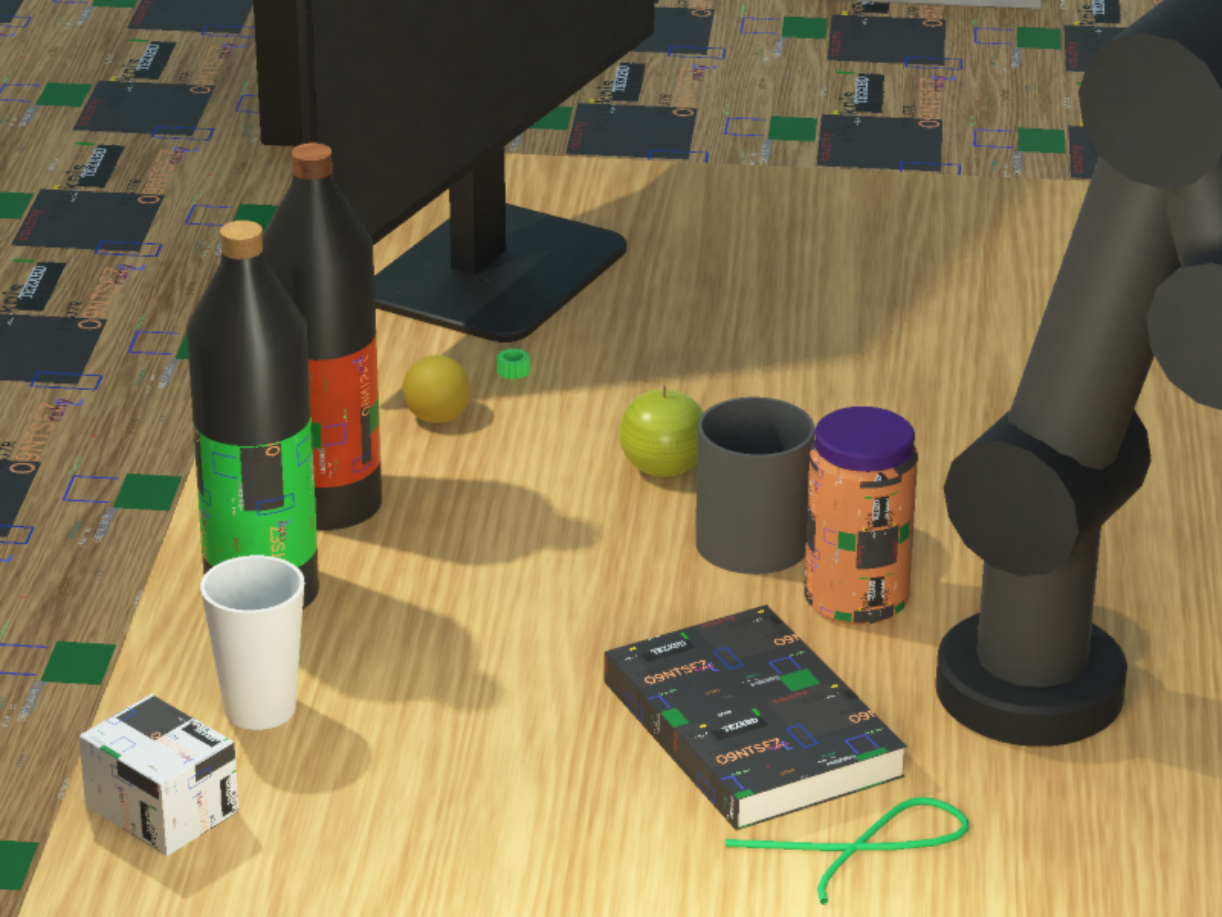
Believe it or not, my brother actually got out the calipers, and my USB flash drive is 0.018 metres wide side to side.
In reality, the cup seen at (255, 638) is 0.06 metres wide.
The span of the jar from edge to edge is 0.08 metres.
